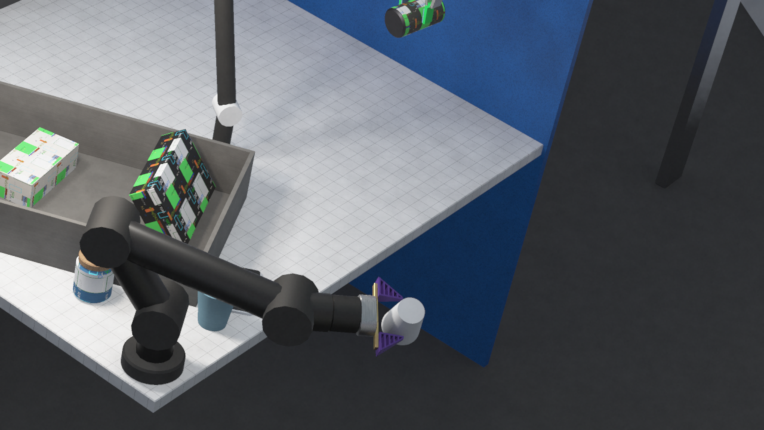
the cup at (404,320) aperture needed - 0.08 metres.
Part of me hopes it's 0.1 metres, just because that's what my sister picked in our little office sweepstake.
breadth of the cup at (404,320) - 0.08 metres.
